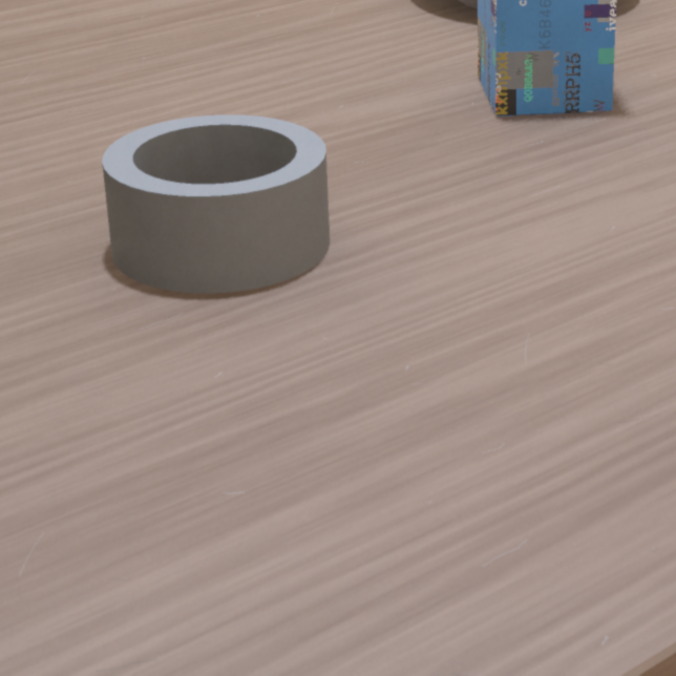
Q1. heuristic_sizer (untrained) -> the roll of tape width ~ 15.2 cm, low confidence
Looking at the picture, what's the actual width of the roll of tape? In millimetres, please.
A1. 100 mm, roughly.

